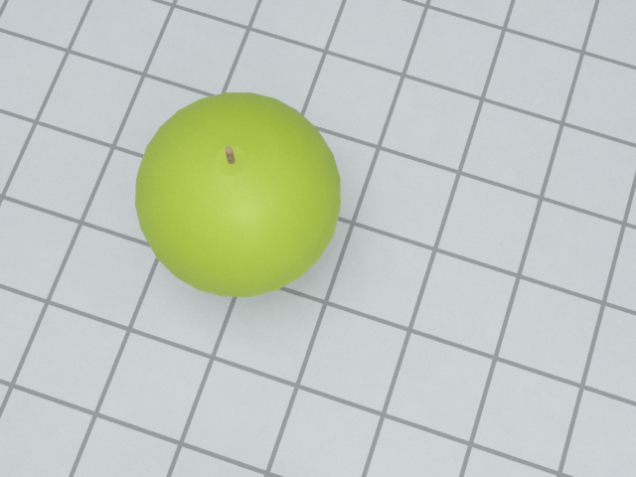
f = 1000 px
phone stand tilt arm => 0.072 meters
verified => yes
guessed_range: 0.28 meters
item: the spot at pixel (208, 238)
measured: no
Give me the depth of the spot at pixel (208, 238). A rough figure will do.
0.34 meters
